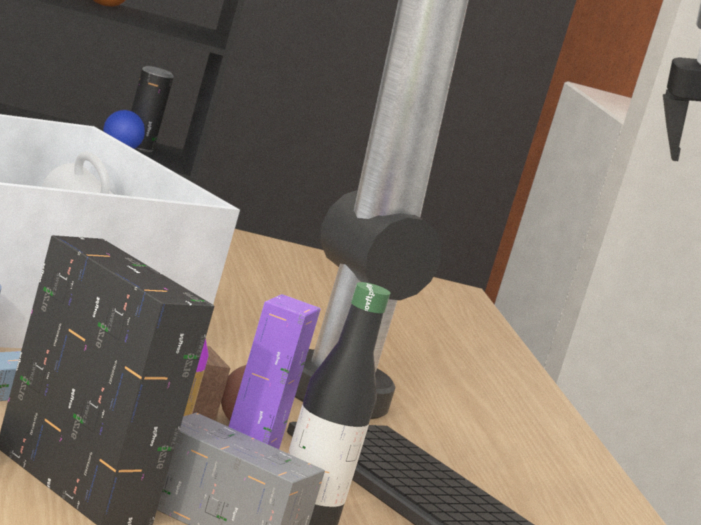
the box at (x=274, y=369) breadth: 5 centimeters
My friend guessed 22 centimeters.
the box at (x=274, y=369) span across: 5 centimeters
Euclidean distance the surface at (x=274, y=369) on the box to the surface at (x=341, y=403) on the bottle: 7 centimeters
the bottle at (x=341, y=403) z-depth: 179 centimeters
